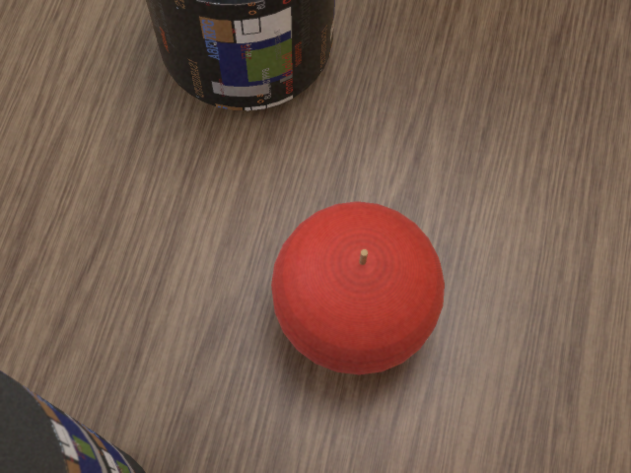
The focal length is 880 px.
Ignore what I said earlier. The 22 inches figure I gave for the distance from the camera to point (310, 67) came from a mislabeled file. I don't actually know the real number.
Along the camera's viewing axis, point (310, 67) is 16 inches out.
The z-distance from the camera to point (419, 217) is 16 inches.
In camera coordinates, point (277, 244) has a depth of 15 inches.
